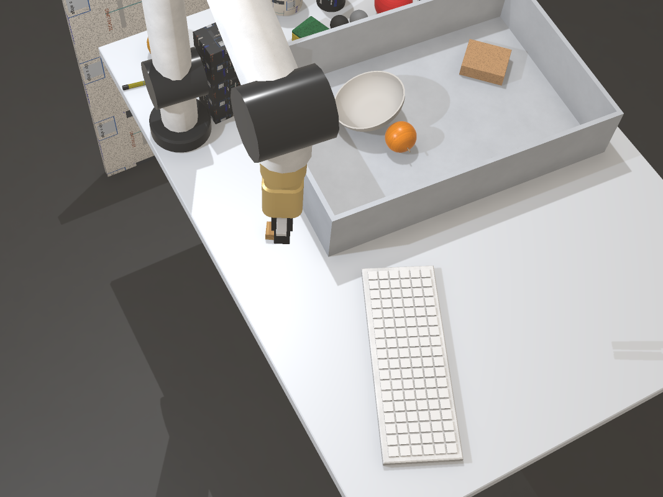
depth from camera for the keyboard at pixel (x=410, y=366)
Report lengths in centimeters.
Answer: 162 cm
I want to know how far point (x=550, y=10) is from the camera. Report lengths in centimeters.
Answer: 305 cm
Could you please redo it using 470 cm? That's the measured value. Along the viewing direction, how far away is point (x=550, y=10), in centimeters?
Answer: 470 cm
